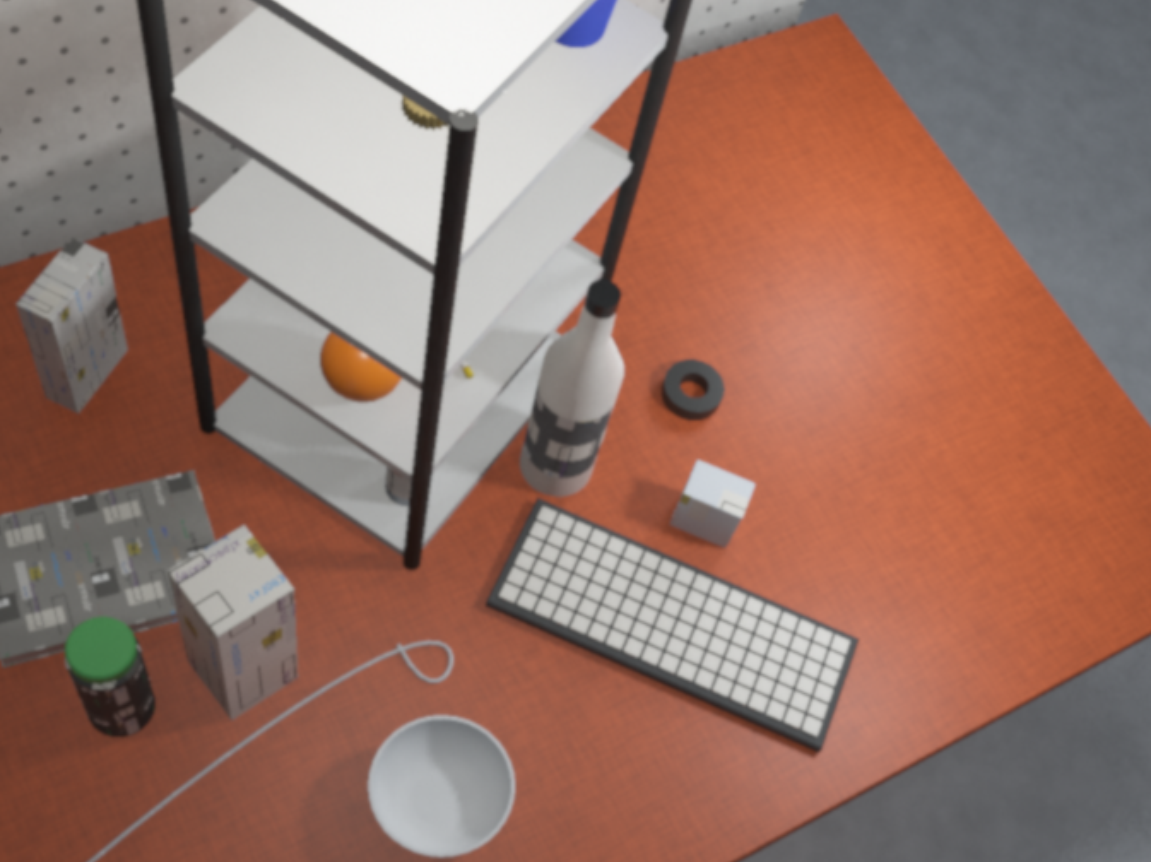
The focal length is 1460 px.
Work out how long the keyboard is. 0.36 meters.
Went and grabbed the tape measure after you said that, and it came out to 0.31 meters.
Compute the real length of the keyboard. 0.31 meters.
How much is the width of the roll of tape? 0.06 meters.
